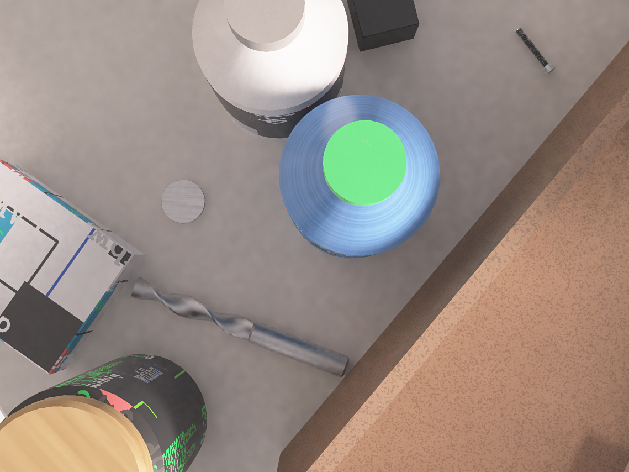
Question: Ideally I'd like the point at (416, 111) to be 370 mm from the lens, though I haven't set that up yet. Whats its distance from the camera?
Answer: 462 mm

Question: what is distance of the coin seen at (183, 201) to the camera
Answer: 459 mm

